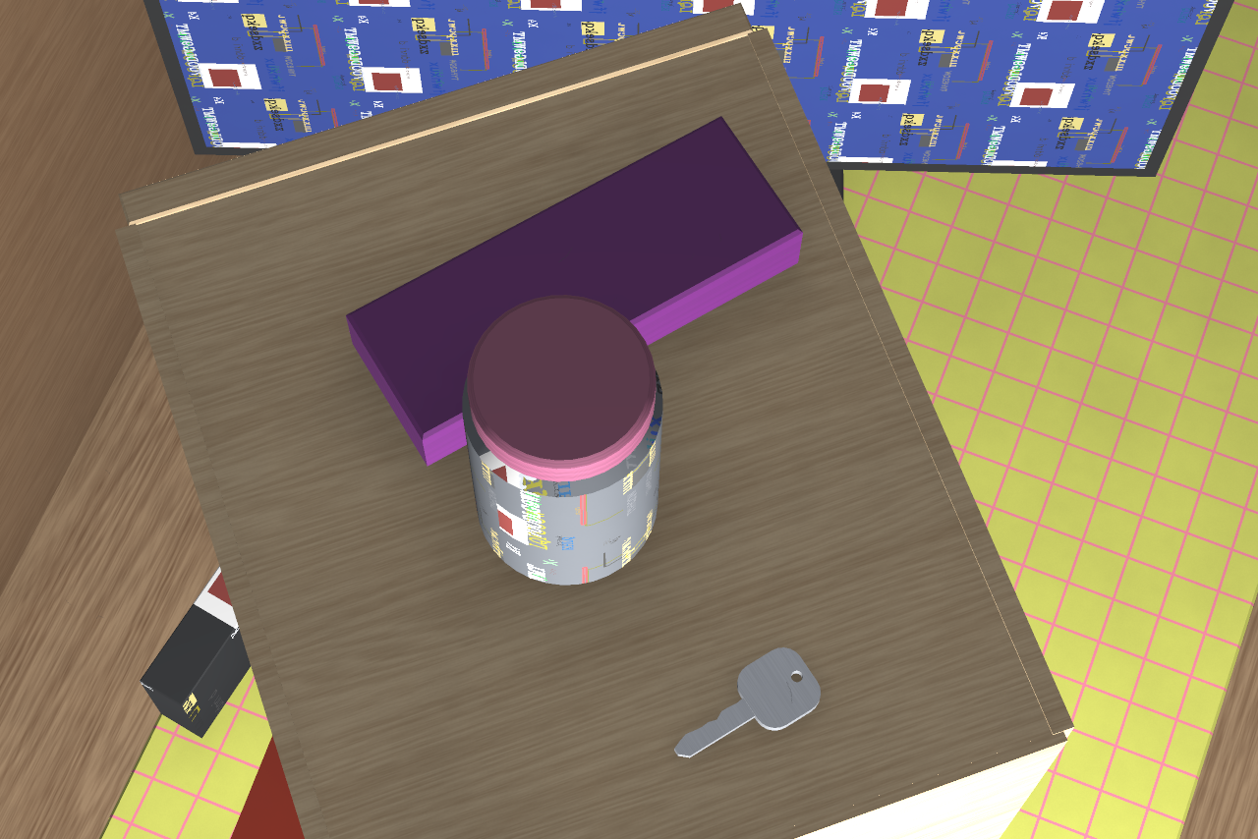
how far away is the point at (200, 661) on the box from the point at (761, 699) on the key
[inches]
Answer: Somewhere around 24.6 in.
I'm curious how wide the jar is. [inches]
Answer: I'd put it at 2.4 in.
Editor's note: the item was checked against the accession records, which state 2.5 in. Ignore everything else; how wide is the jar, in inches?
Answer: 2.5 in
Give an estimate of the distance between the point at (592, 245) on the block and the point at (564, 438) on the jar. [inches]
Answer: I get 5.7 in.
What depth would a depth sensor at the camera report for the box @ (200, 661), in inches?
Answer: The depth is 56.8 in.
